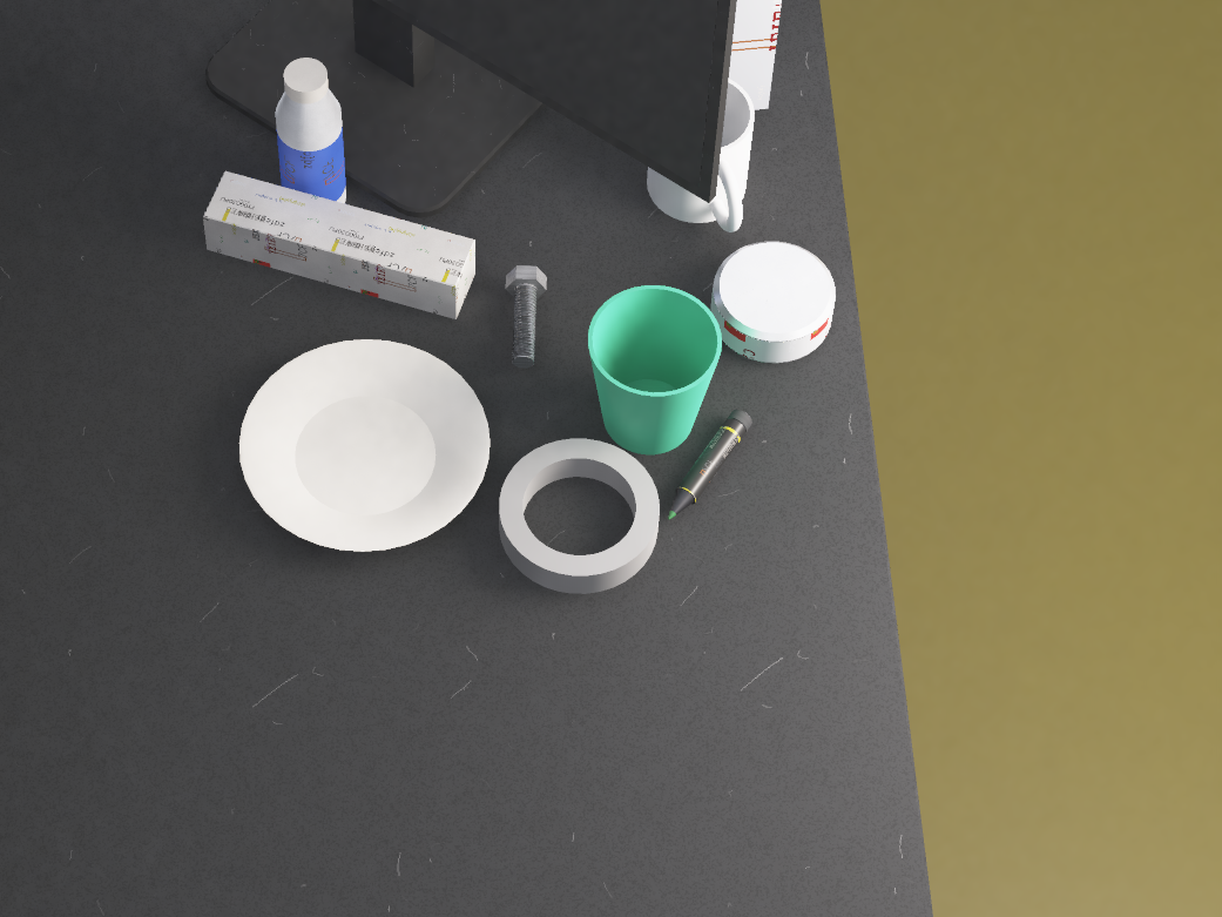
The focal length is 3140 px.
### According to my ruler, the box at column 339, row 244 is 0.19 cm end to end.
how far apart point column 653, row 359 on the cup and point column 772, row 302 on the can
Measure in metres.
0.09 meters

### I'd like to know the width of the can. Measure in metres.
0.08 meters

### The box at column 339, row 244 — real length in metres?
0.19 cm can't be right. It looks like about 0.19 meters.

